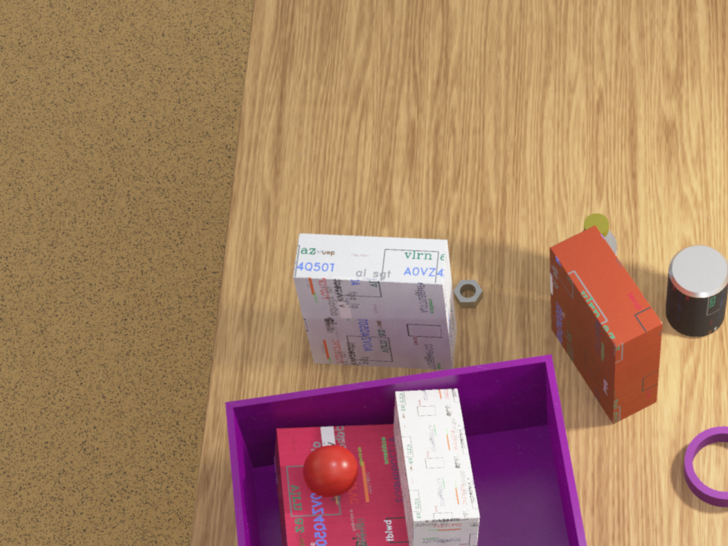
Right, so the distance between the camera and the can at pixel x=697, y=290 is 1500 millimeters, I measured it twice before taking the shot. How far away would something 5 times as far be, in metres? 7.5
